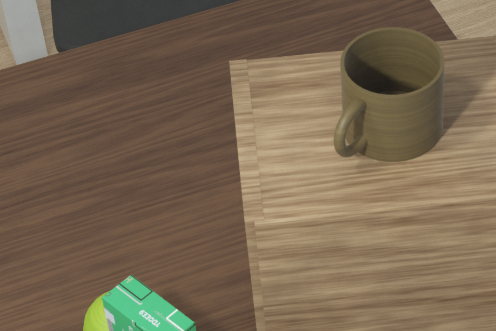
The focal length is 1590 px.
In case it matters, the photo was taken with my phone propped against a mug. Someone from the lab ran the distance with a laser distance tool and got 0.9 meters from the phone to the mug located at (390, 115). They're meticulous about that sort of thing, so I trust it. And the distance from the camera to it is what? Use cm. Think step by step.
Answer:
Depth = 90.0 cm (as stated)
Answer: 90.0 cm
